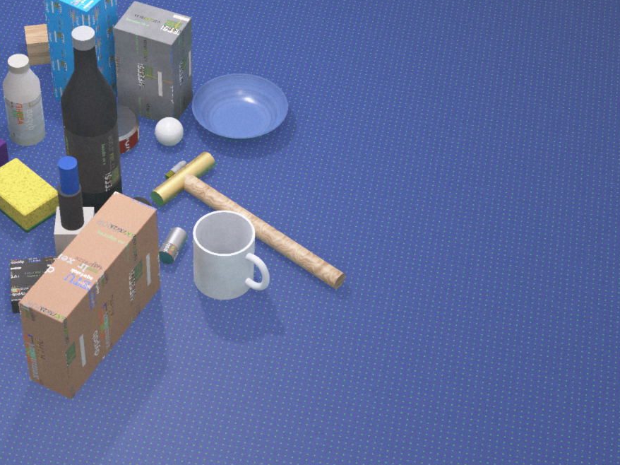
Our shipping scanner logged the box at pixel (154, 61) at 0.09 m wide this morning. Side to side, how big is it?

0.09 m

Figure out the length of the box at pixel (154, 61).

Roughly 0.14 m

